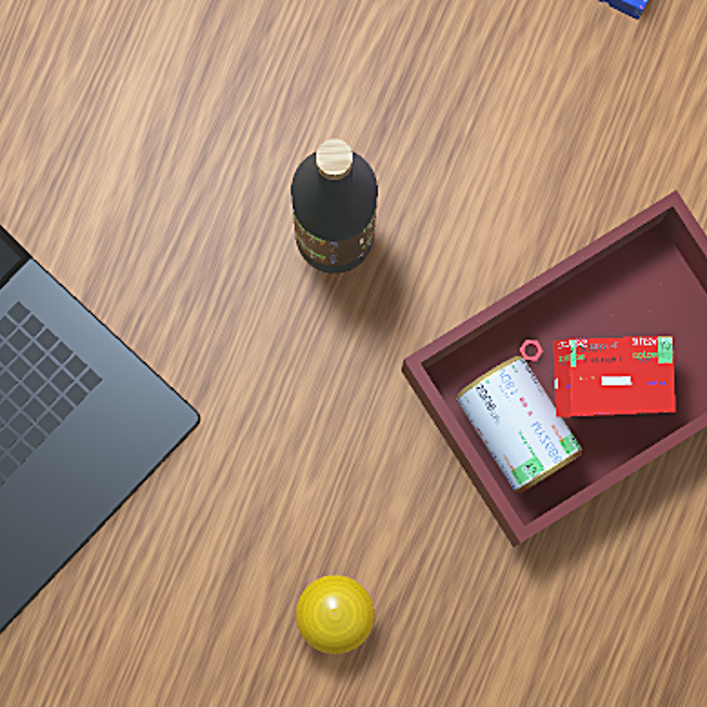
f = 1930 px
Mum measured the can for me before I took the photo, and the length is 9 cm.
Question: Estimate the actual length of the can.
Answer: 9 cm.

